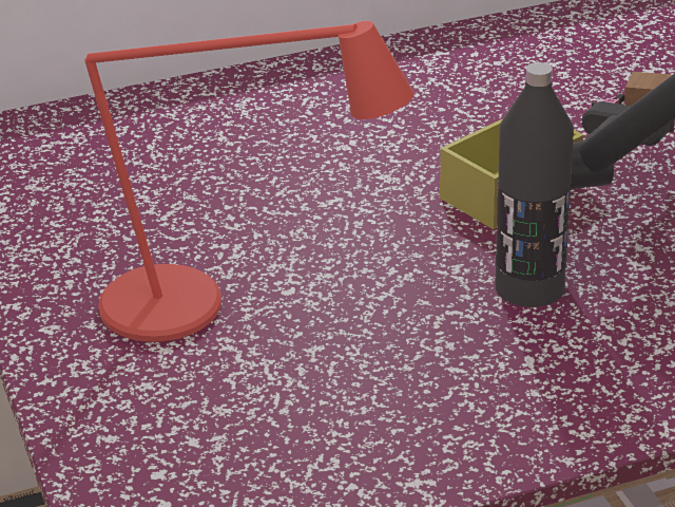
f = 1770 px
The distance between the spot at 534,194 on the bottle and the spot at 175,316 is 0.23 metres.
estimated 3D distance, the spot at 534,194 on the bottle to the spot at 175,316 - 0.23 metres.
